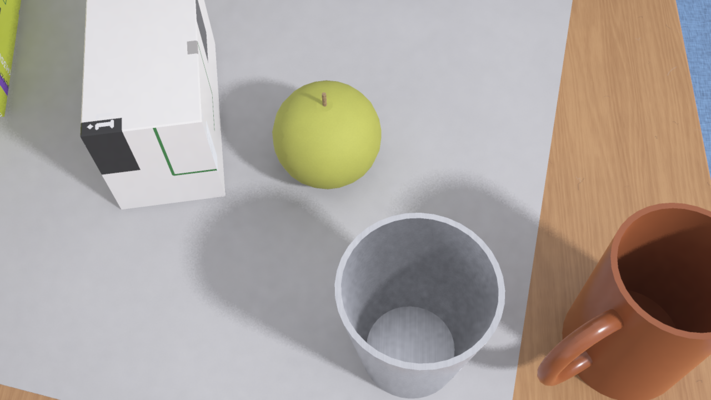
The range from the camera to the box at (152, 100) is 0.425 m.
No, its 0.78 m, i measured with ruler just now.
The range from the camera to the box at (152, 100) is 0.78 m.
